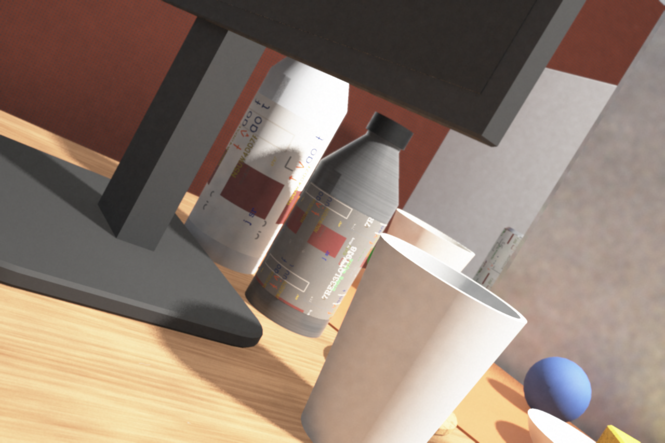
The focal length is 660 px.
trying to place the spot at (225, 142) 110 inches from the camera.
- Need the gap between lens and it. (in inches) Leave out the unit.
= 133
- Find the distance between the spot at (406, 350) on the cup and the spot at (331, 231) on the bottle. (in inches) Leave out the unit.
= 6.1
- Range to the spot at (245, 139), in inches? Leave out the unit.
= 19
